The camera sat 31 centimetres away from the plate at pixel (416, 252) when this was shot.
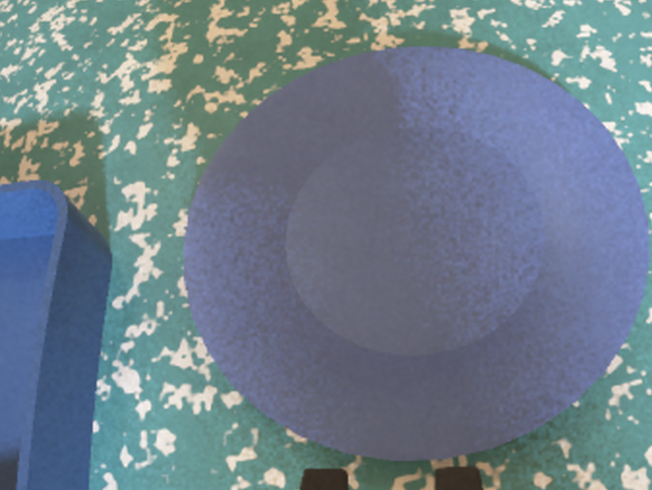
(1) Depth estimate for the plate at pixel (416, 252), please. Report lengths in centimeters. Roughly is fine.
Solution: 31 centimetres.
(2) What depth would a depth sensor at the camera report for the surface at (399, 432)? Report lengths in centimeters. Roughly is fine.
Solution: About 26 centimetres.
